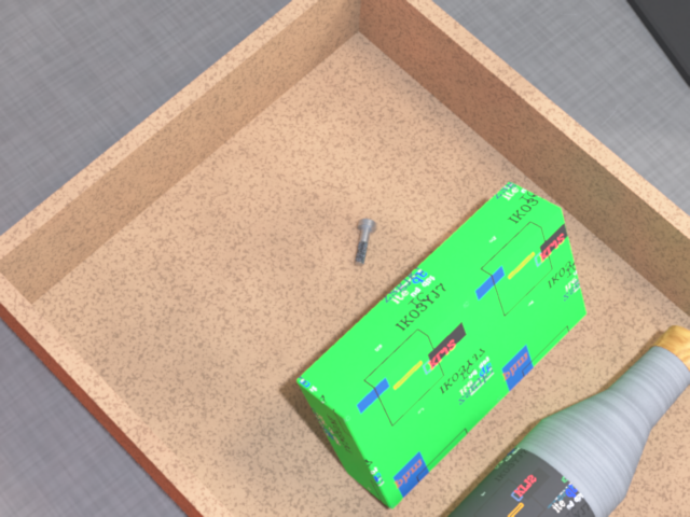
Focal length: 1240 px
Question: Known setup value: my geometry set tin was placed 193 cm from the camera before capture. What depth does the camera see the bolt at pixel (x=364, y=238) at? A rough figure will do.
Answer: Roughly 74 cm from the viewpoint.

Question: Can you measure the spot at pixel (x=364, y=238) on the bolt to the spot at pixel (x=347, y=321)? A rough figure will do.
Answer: They're about 5 cm apart.

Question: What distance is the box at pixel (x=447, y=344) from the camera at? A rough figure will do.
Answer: Its depth is about 64 cm.

